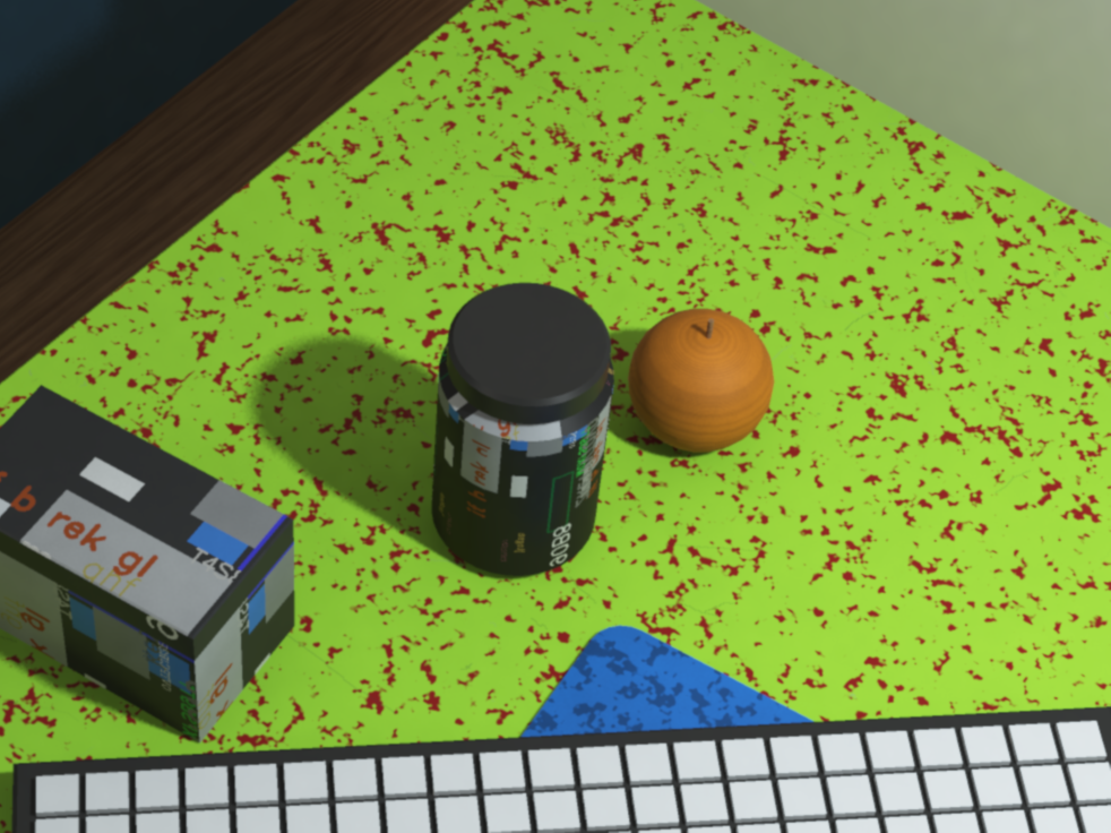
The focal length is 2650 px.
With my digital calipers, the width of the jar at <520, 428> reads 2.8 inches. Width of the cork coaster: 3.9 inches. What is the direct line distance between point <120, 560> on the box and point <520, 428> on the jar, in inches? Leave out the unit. 6.8
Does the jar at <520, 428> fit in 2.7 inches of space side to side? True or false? False
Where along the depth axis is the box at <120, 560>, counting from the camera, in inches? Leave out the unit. 42.3
